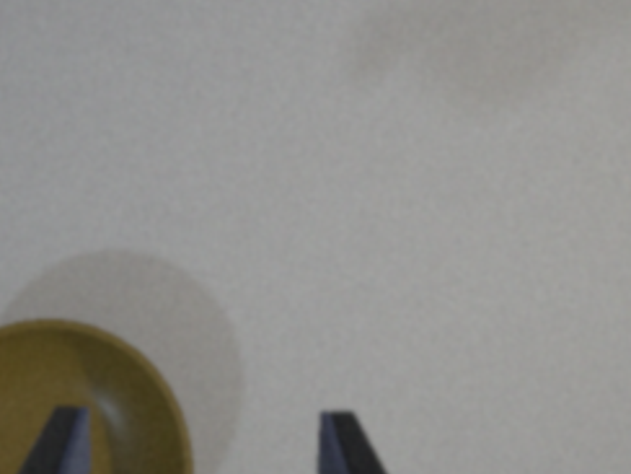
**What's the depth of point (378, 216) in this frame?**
32.3 cm

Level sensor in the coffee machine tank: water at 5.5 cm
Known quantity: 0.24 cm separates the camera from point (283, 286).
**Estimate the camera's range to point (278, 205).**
30.2 cm

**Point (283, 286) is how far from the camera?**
About 29.5 cm, going by the photo. Is 0.24 cm a typo?

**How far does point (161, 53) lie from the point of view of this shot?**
29.5 cm

